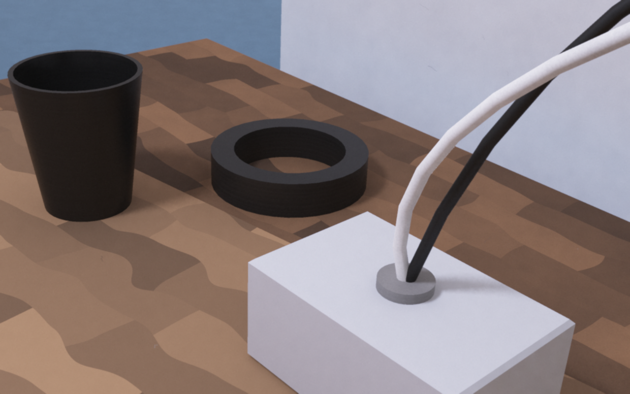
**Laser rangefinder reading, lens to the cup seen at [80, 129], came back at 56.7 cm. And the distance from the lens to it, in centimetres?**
56.7 cm

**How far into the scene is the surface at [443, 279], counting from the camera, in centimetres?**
44.2 cm

